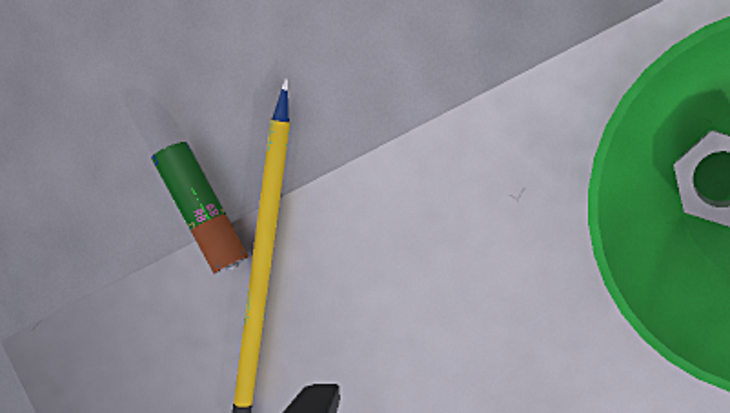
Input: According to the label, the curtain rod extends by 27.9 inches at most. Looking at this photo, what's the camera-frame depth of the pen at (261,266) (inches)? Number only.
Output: 11.7
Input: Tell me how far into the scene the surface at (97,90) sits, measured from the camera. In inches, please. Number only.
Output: 12.7
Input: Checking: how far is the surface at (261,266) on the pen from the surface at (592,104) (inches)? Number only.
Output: 5.4
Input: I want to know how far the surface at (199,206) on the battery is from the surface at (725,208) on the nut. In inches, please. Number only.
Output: 7.4
